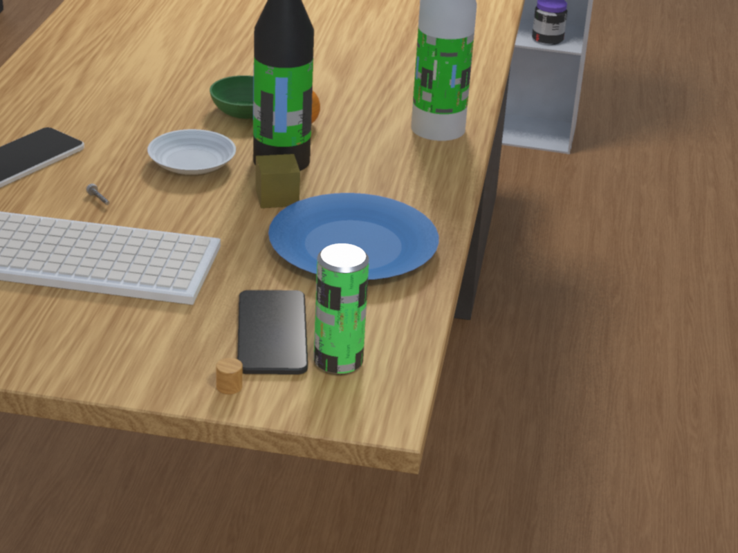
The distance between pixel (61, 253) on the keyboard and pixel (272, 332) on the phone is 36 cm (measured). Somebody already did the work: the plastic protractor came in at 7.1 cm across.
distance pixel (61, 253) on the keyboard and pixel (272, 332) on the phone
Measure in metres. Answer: Using the given value, 0.36 meters.
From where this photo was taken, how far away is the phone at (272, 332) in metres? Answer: The depth is 2.02 meters.
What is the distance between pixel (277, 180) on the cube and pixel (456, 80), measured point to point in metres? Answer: Straight line: 0.4 meters.
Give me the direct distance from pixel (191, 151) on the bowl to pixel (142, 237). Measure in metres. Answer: 0.32 meters
